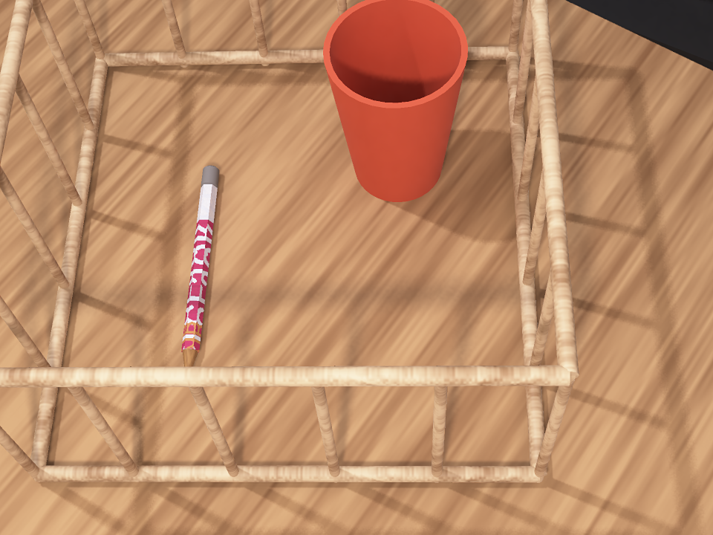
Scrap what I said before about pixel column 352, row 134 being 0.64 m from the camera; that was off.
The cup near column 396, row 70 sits 0.57 m from the camera.
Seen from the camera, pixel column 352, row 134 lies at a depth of 0.54 m.
